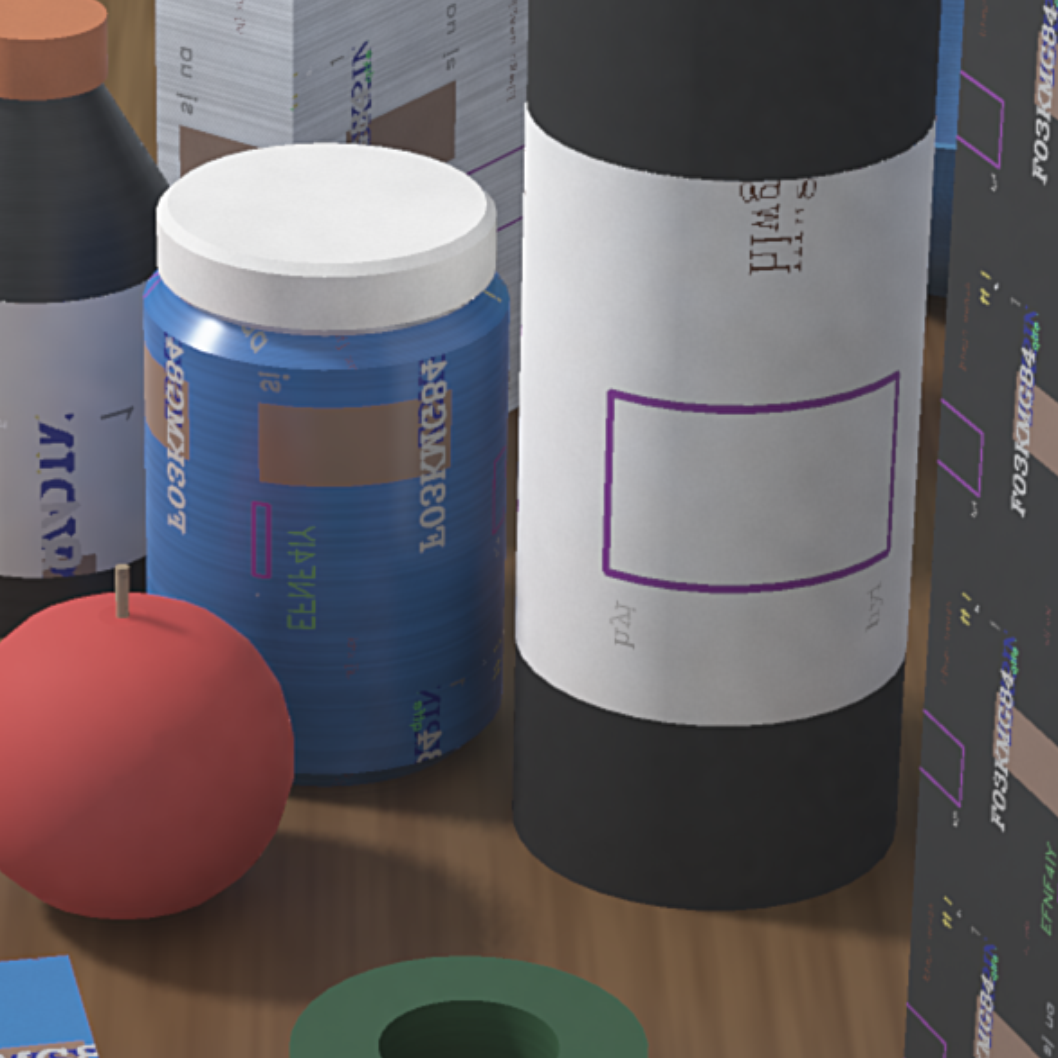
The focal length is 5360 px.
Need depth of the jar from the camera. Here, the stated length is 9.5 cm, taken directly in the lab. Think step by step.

Physical size = 9.5 cm (as stated)
Edges: (326, 145), (326, 784)
Apparent size = 784 - 145 = 639 px
Distance from the camera = focal length * physical size / apparent size = 5360 * 9.5 / 639 = 79.7 cm
